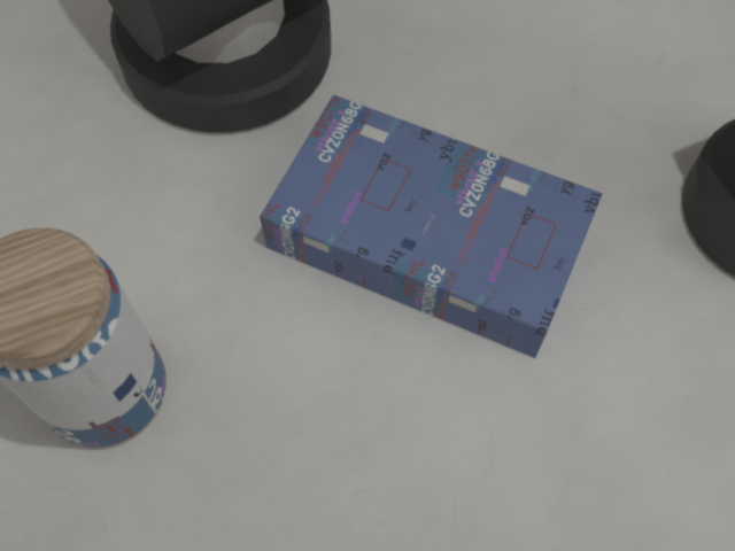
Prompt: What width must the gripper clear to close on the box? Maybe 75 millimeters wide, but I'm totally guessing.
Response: 99 millimeters

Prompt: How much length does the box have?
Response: 166 millimeters

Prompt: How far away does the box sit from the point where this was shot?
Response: 478 millimeters

